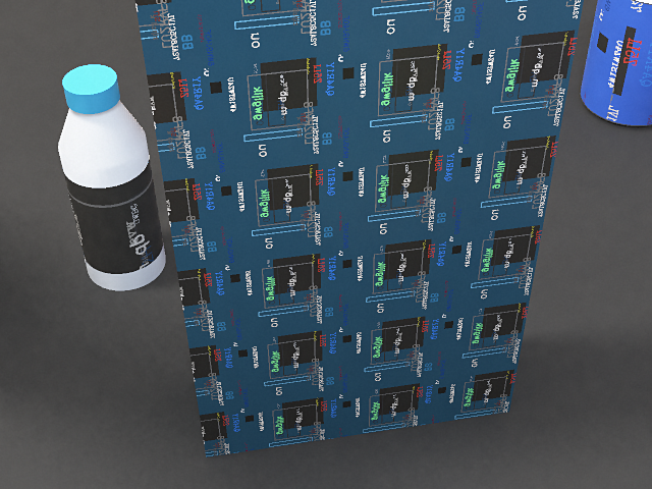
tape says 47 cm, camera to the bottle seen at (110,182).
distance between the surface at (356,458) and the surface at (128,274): 15 cm.
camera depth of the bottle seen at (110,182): 47 cm.
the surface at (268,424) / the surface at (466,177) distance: 15 cm.
